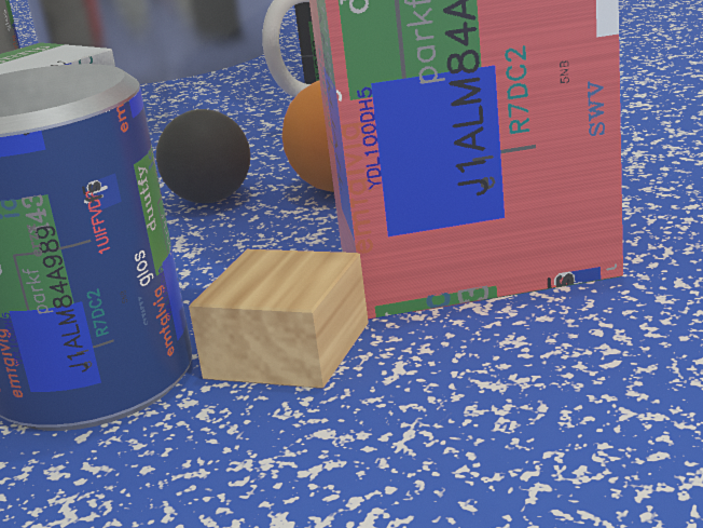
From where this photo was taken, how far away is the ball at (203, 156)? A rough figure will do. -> 0.54 m
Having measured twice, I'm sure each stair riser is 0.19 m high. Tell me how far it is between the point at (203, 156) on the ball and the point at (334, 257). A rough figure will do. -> 0.16 m
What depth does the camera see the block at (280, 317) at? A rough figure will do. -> 0.37 m
